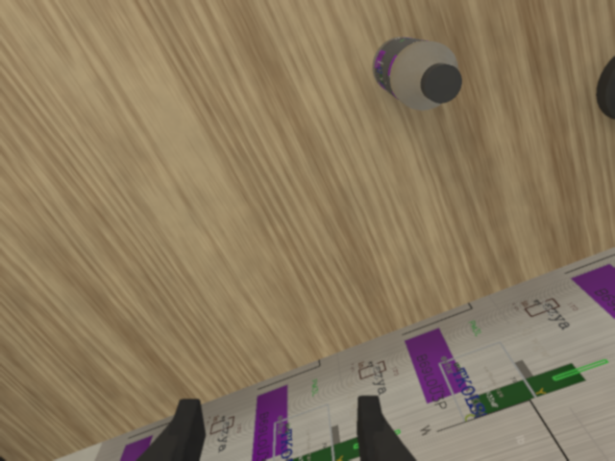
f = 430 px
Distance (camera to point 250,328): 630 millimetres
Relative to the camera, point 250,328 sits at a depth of 630 millimetres.
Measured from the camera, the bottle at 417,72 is 354 millimetres away.
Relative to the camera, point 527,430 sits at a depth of 588 millimetres.
